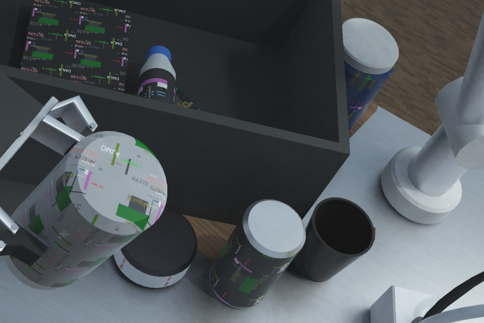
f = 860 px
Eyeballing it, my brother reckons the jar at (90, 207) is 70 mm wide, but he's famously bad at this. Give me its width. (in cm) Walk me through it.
Distance from the camera ≈ 56.4 cm
Opposite edges: (46, 176), (119, 249)
Span in the image = sqrt((119 - 46)^2 + (249 - 176)^2) = 103 px
Physical span = distance from the camera * span in the image / focal length = 56.4 * 103 / 860 = 6.8 cm
